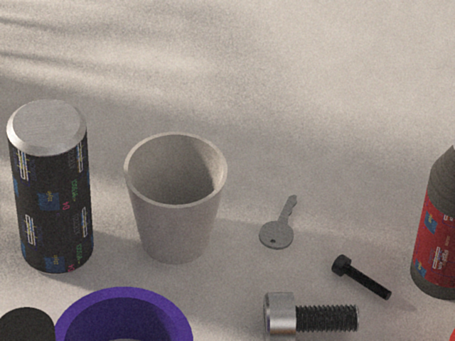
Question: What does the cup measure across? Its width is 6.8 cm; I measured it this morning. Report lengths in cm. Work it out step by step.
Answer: Real size ≈ 6.8 cm (as stated)
No estimate is needed, so the answer is 6.8 cm.
